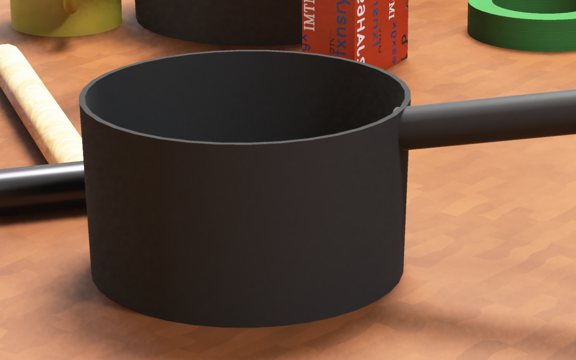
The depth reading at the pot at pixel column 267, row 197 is 93.5 centimeters.
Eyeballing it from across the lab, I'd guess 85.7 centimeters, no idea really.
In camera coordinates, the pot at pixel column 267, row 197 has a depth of 93.5 centimeters.
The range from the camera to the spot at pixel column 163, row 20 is 147.9 centimeters.
